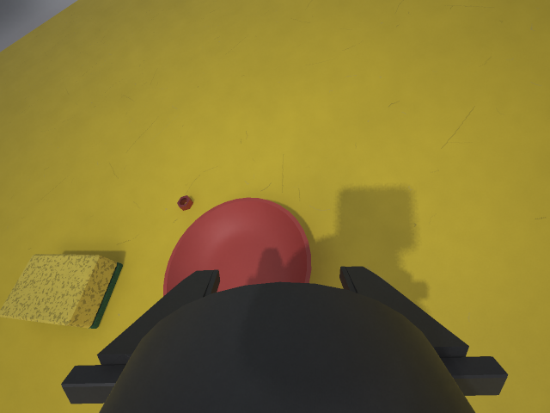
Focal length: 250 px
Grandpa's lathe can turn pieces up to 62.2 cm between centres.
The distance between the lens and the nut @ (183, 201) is 26.1 cm.
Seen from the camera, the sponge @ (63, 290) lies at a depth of 21.3 cm.
